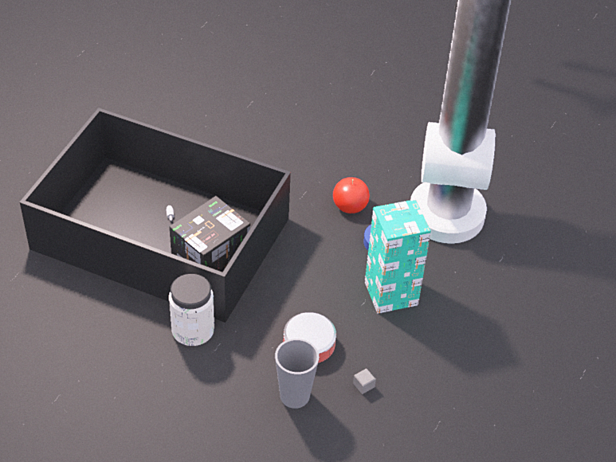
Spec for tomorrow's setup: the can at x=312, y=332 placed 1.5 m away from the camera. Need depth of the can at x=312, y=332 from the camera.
1.91 m.
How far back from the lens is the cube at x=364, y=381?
1.86 m.
